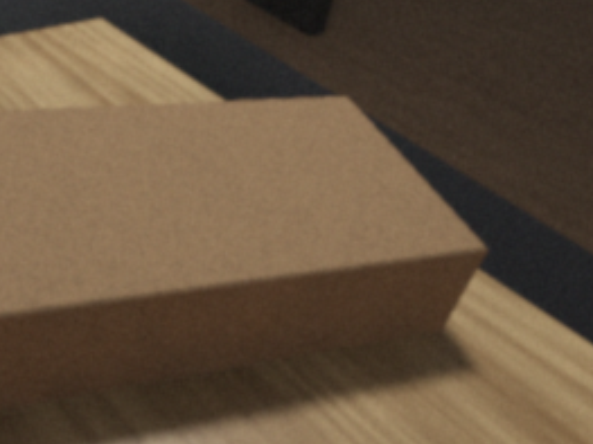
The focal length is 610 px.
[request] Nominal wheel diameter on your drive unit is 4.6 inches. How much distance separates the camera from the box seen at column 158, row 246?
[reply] 6.5 inches
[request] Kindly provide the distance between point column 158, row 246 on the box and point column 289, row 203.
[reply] 1.9 inches
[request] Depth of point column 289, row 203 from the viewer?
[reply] 7.6 inches
